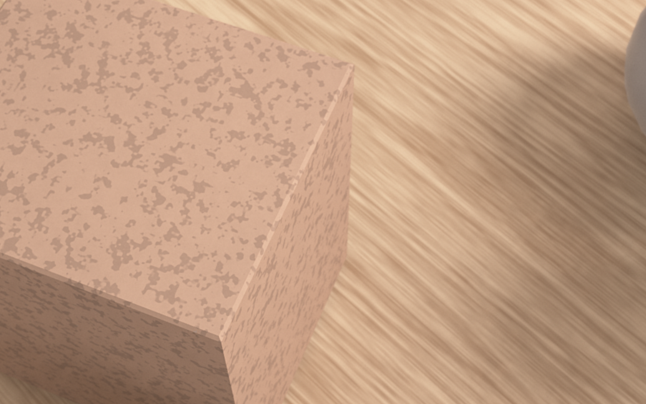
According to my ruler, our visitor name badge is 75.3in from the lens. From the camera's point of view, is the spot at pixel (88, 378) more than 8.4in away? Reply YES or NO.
YES
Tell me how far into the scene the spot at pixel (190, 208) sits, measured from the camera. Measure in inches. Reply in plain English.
8.6in, roughly.
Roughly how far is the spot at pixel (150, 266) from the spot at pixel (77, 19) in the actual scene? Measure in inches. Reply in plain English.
It's about 2.6in.
